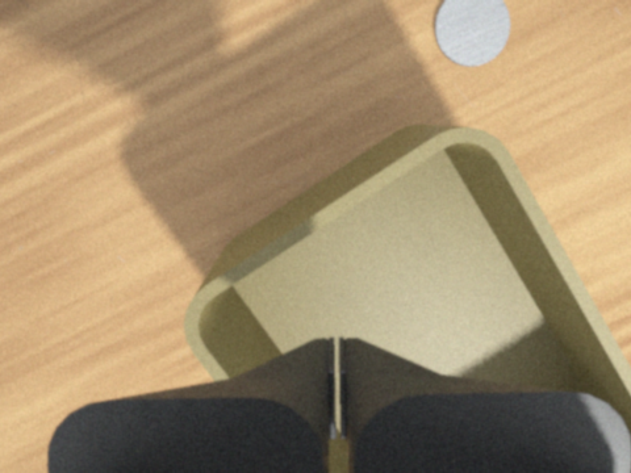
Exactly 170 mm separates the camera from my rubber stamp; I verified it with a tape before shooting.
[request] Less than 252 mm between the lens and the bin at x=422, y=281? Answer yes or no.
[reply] yes
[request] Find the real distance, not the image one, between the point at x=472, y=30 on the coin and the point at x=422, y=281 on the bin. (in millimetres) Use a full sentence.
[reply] Measured in 3D, the distance from the point at x=472, y=30 on the coin to the point at x=422, y=281 on the bin is 87 mm.
